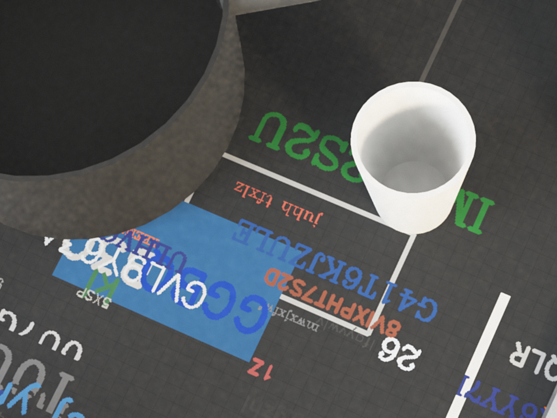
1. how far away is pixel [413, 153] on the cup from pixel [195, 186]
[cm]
12.7 centimeters
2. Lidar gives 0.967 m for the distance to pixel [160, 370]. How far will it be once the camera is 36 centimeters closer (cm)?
60.7 centimeters
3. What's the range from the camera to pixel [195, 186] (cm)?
99.3 centimeters
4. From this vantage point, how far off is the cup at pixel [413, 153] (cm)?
97.9 centimeters
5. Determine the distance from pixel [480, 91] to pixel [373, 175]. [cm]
9.2 centimeters
